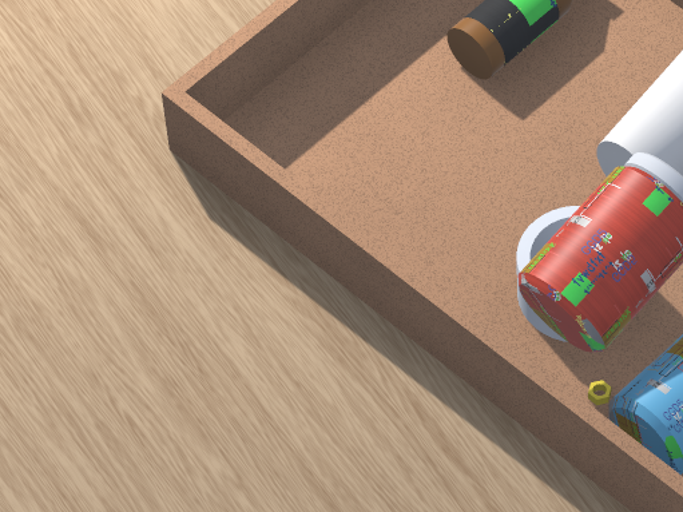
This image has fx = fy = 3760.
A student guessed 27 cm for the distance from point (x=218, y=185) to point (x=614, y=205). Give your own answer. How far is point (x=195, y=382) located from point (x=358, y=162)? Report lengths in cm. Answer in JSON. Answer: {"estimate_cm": 24}
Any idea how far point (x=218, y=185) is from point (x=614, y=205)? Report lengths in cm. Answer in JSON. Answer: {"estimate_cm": 36}
